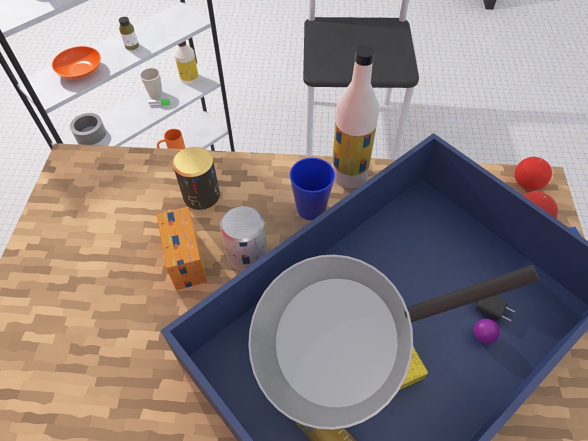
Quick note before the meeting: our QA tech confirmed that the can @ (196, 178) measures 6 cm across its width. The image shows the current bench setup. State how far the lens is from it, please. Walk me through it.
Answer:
Real size = 6.0 cm (as stated)
Opposite edges: (178, 182), (215, 173)
Size in the image = sqrt((215 - 178)**2 + (182 - 173)**2) = 38 px
Focal length ~ 500 px
Distance from the camera = focal length * real size / size in the image = 500 * 6.0 / 38 = 78.9 cm
